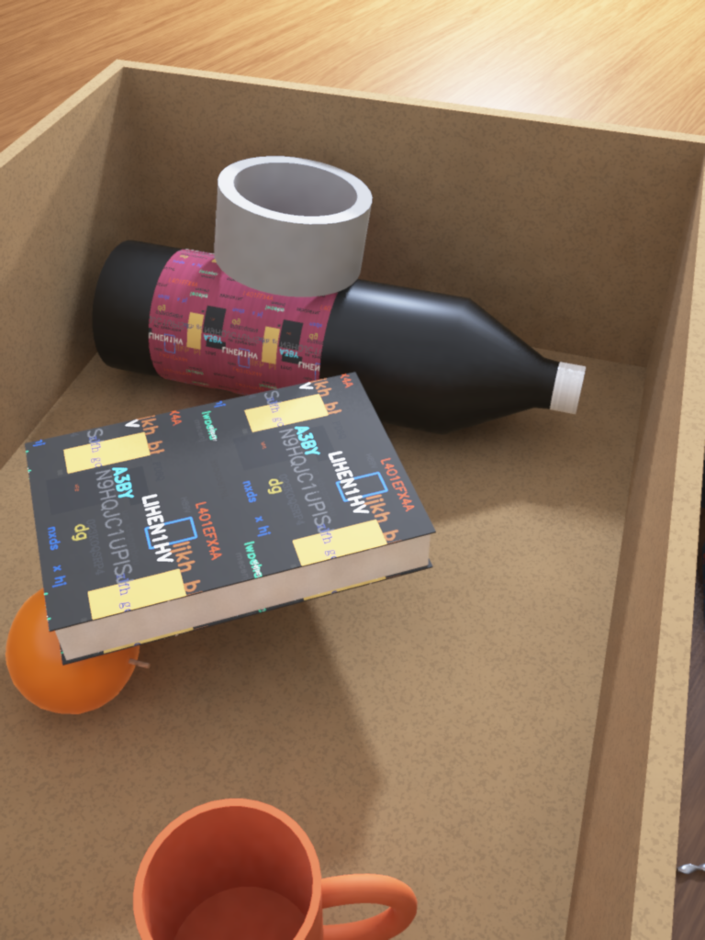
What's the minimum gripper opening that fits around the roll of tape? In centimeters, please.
9 centimetres

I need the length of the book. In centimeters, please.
17.5 centimetres

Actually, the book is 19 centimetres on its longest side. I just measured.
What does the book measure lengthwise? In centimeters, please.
19 centimetres

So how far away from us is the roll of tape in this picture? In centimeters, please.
61 centimetres

